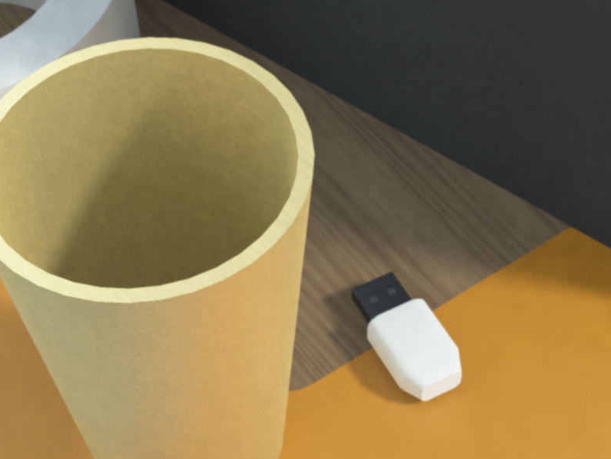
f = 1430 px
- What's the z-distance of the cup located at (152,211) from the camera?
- approx. 319 mm
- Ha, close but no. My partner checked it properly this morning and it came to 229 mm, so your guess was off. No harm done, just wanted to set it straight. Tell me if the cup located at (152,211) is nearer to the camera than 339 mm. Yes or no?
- yes
